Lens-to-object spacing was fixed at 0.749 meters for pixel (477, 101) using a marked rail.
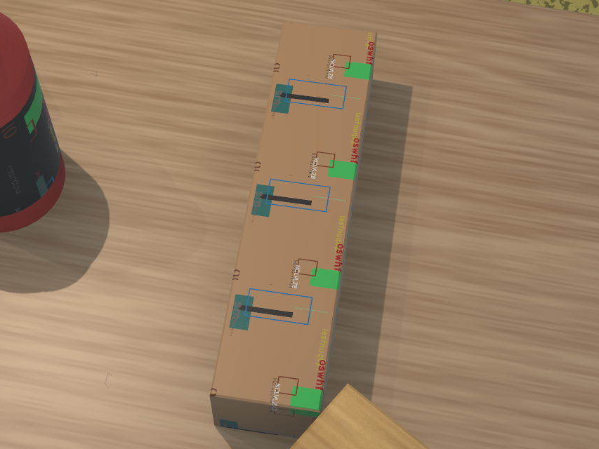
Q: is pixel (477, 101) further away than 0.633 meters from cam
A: yep
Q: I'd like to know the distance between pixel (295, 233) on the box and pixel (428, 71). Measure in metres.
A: I get 0.168 meters.
